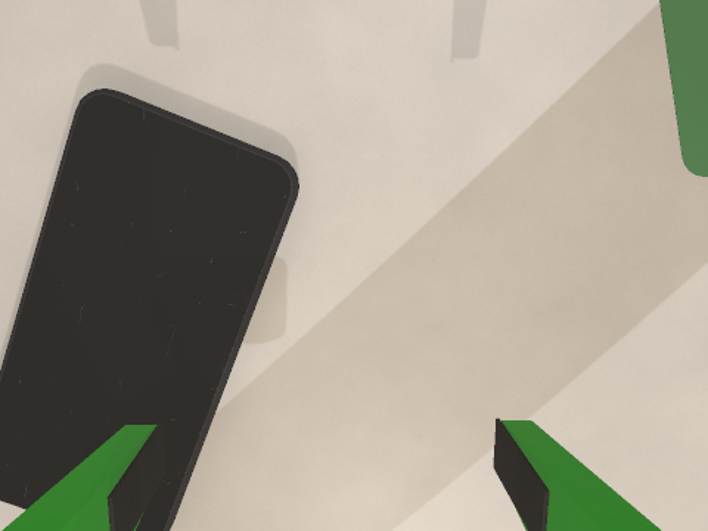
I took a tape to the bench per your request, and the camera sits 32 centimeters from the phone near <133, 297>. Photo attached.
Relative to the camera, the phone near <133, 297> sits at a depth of 32 centimeters.
